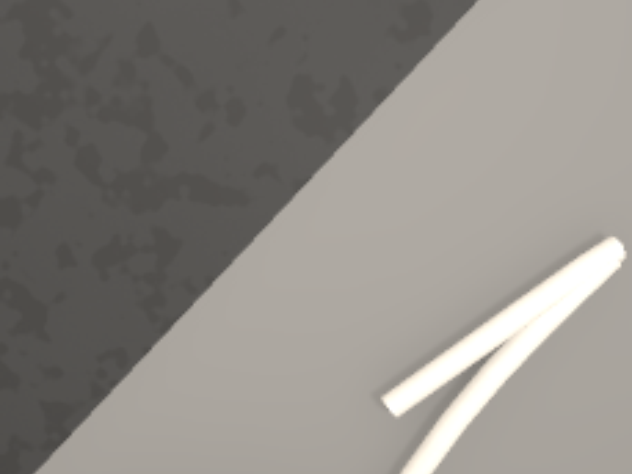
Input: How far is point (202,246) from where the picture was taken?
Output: ~4.8 inches
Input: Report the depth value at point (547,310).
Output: ~5 inches
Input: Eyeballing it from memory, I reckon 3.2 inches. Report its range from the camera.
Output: ~5 inches
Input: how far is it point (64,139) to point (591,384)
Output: ~4.1 inches
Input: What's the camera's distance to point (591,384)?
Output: ~5.3 inches
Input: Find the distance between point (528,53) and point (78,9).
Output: ~2.9 inches
